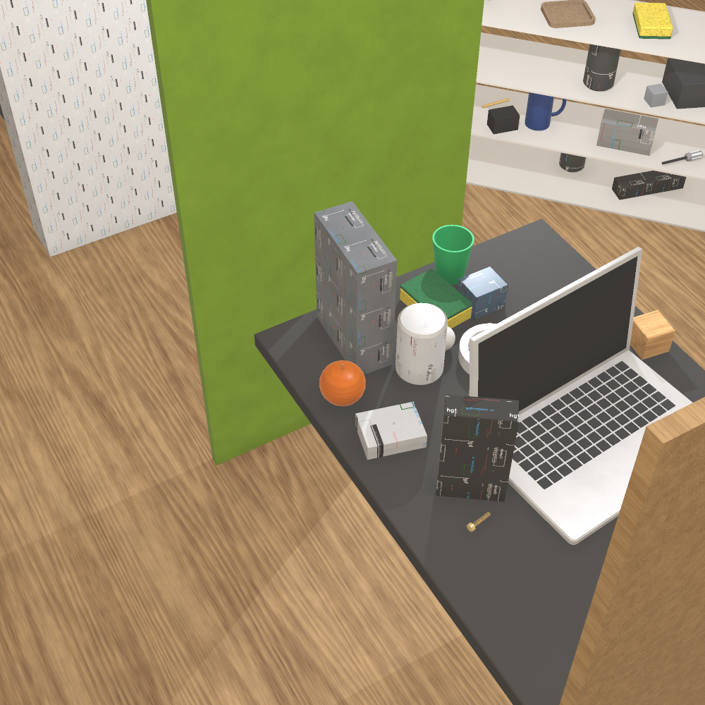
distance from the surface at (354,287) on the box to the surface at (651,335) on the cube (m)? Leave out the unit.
0.5
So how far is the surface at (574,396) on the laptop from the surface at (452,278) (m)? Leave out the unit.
0.3
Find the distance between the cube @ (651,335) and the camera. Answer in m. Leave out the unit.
1.7
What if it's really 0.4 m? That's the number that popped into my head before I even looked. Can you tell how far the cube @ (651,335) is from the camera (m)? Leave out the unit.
1.7
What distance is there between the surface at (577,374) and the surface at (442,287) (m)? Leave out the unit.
0.3
